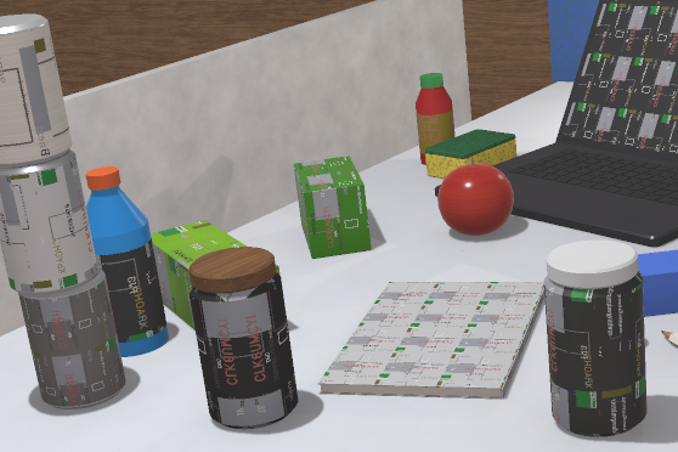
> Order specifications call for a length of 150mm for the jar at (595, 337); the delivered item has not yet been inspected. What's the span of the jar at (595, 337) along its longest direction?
around 147mm
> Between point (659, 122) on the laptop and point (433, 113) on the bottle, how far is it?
around 289mm
